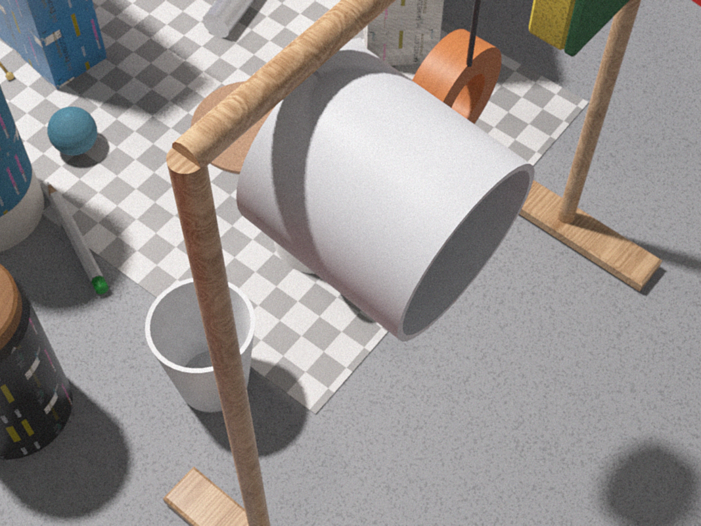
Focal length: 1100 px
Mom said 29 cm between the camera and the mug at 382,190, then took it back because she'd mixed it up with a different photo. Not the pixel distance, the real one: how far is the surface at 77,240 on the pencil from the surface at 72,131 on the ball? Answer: ~9.3 cm
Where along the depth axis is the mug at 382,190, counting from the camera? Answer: ~37.8 cm
